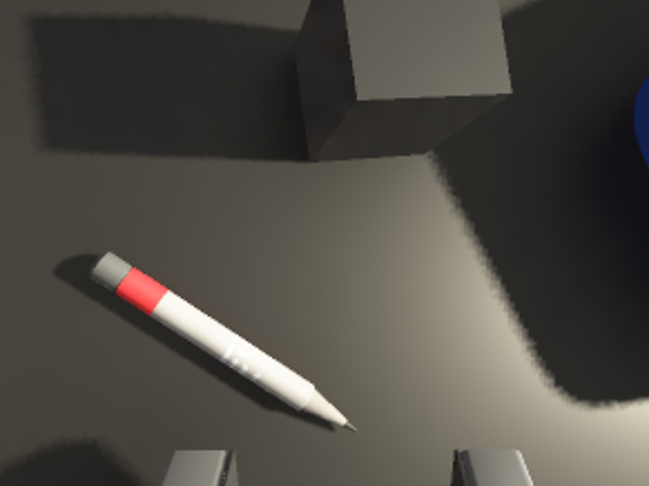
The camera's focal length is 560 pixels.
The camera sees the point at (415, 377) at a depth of 17.1 cm.
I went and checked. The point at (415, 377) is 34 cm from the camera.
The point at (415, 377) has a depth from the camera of 34 cm.
